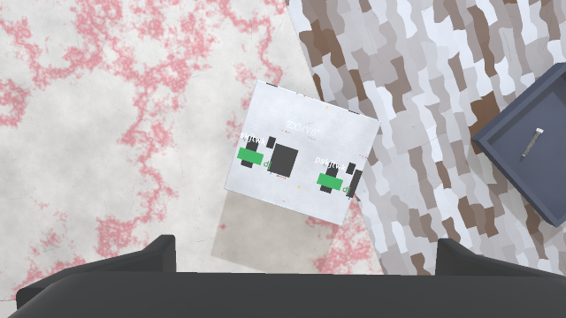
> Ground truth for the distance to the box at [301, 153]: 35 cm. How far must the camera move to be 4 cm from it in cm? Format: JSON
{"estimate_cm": 31}
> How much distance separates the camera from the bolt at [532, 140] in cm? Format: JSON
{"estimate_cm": 39}
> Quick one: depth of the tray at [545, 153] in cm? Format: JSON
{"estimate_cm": 40}
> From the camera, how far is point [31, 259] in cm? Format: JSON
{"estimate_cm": 44}
